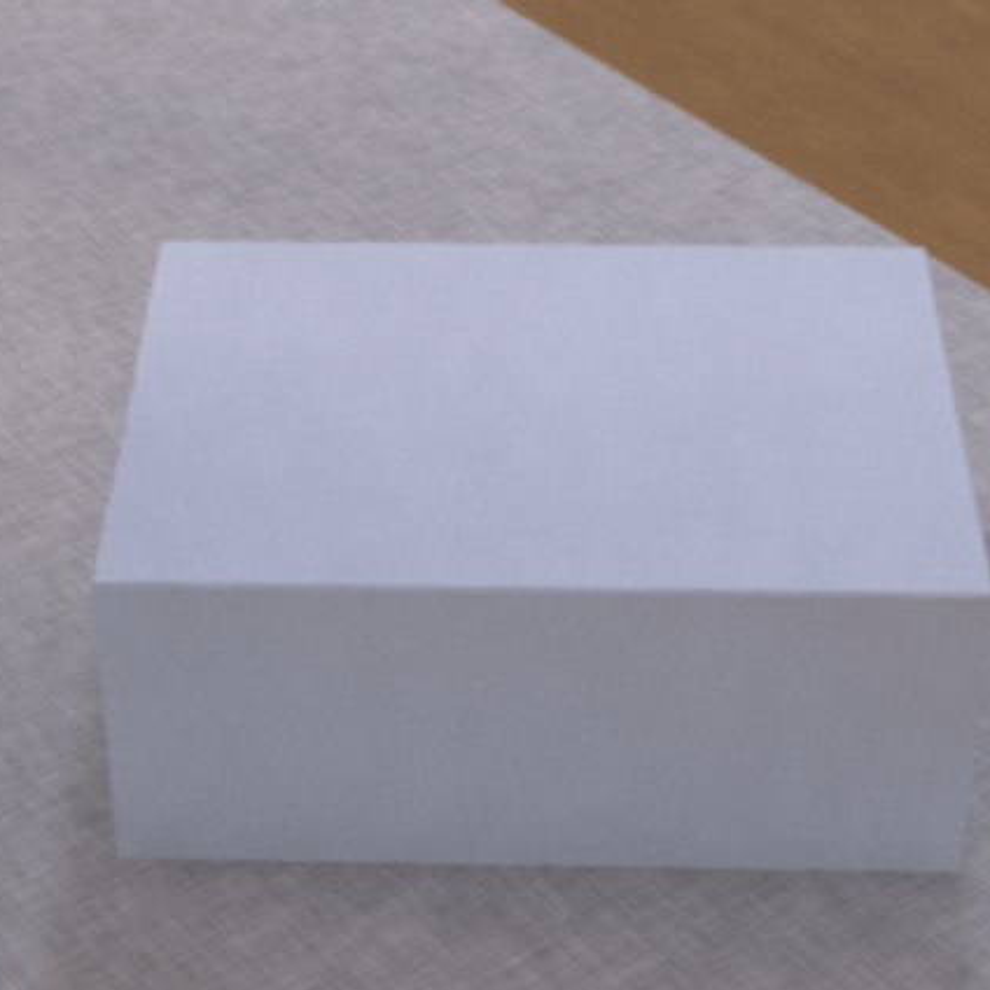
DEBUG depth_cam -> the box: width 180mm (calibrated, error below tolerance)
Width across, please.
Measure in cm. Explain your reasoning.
Physical span = 18.0 cm (from the question)
Answer: 18.0 cm
